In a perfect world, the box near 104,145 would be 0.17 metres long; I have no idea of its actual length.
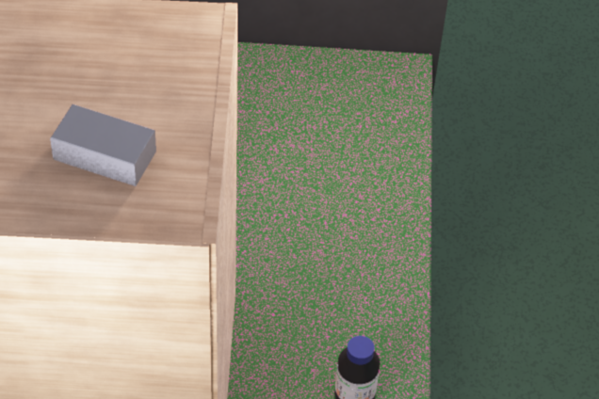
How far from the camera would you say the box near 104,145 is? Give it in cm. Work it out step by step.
Physical size ~ 8.7 cm
Opposite edges: (56, 129), (151, 160)
Size in pixels = sqrt((151 - 56)**2 + (160 - 129)**2) = 100 px
Focal length ~ 1520 px
Depth = focal length * physical size / size in pixels = 1520 * 8.7 / 100 = 132.2 cm
